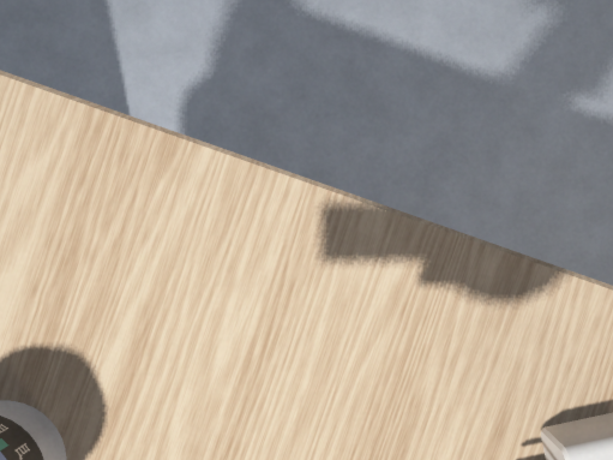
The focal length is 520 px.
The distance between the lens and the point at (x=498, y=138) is 102 cm.
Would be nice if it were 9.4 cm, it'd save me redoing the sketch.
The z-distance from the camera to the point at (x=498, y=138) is 102 cm.
